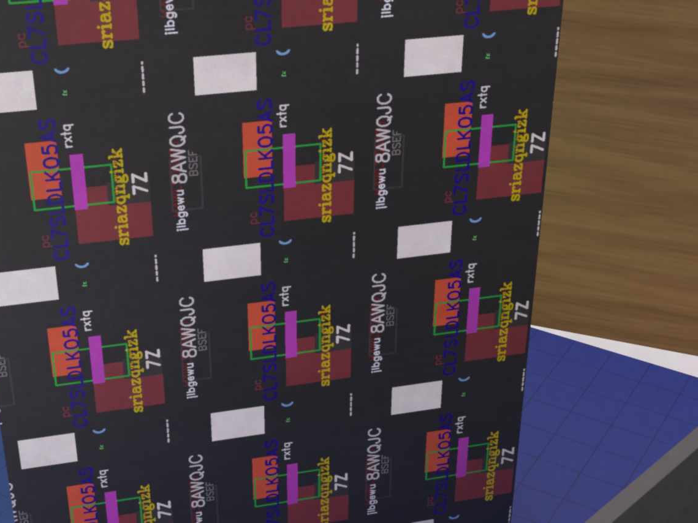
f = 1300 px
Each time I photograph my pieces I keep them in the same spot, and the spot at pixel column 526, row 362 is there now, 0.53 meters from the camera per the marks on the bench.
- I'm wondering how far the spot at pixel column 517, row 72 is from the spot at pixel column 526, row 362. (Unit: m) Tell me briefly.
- Straight line: 0.128 meters.
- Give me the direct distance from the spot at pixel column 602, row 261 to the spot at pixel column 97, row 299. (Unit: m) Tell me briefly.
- Straight line: 0.639 meters.
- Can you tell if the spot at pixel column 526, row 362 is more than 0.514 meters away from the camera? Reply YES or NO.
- YES
